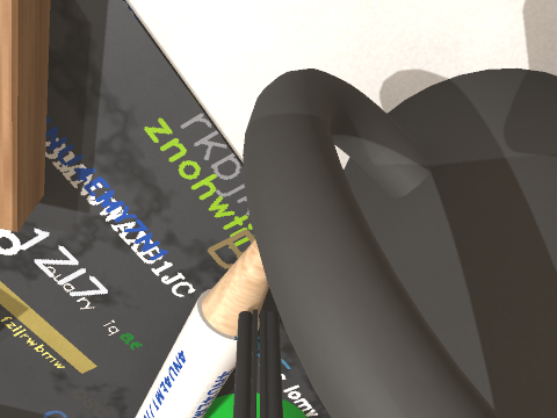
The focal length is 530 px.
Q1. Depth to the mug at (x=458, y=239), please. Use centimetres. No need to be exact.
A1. Roughly 8 cm from the viewpoint.

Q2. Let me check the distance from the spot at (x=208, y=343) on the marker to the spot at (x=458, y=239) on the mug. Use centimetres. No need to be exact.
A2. It's about 8 cm.

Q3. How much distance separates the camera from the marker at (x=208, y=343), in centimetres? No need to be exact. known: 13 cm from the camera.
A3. The depth is 13 cm.

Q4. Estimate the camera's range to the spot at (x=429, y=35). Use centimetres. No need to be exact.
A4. 11 cm.

